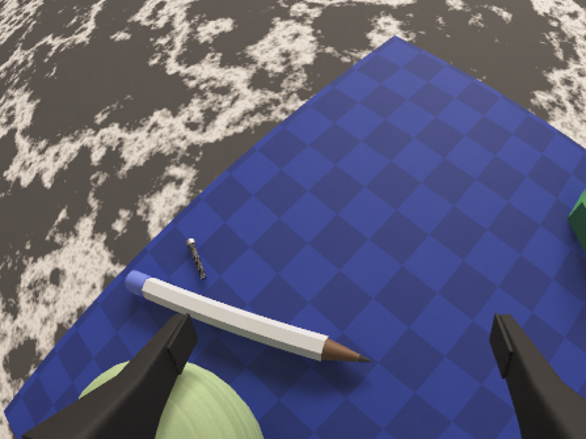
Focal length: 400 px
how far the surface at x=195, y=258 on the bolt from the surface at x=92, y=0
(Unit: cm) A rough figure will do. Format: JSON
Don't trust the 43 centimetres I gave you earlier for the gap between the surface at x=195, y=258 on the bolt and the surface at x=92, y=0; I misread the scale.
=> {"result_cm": 34}
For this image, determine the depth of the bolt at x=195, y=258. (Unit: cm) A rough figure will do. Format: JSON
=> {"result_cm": 17}
